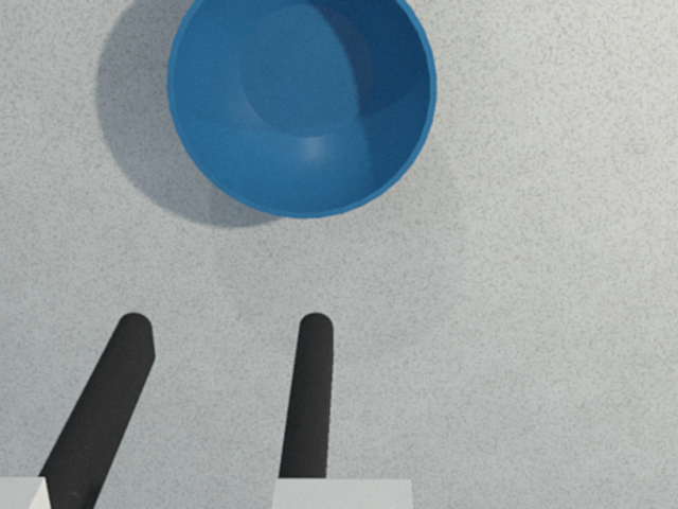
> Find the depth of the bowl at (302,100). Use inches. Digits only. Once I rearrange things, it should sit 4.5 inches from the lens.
17.1
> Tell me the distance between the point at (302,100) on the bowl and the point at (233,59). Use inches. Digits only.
1.5
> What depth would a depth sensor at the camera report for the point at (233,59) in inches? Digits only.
16.7
